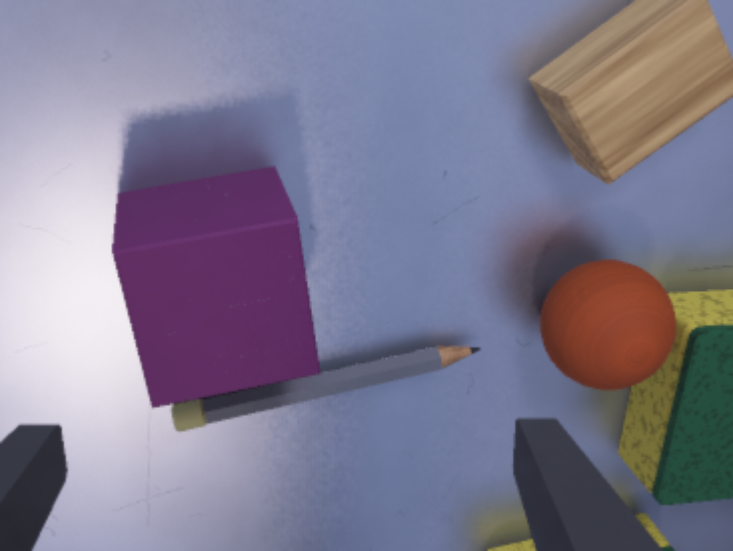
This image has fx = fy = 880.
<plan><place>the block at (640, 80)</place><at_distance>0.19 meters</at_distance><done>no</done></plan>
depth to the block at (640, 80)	0.261 meters
